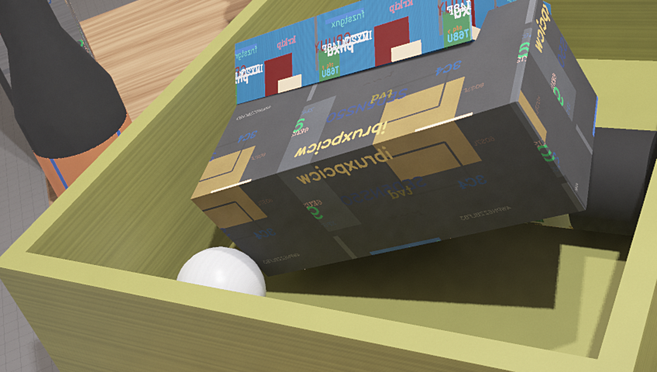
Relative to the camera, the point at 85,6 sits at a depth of 2959mm.
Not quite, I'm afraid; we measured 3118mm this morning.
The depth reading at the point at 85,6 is 3118mm.
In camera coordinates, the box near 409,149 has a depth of 436mm.
